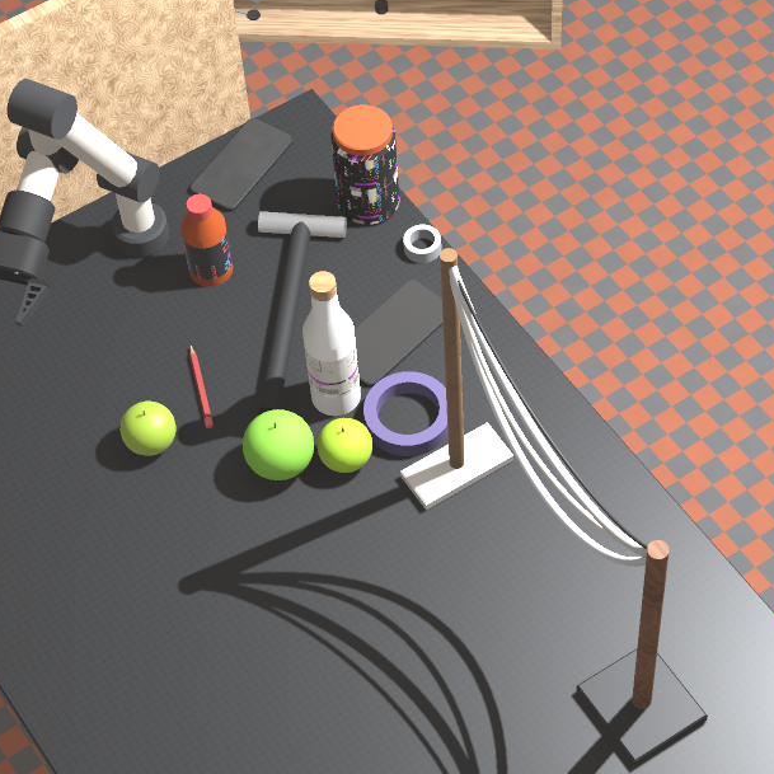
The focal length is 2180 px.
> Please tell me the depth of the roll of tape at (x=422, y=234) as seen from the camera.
~2.79 m
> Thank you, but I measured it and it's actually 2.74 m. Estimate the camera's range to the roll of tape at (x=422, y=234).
2.74 m
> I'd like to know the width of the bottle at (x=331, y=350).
~0.06 m
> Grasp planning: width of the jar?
~0.08 m
